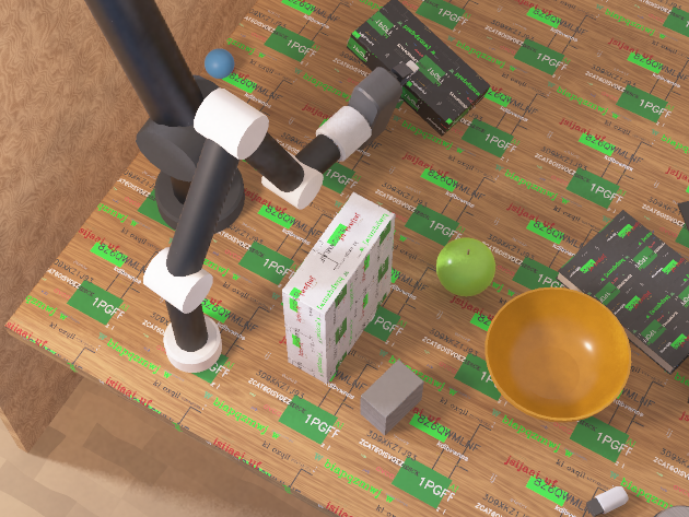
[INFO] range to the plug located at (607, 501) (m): 1.63
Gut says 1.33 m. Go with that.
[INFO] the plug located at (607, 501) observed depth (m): 1.63
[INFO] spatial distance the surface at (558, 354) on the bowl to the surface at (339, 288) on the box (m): 0.34
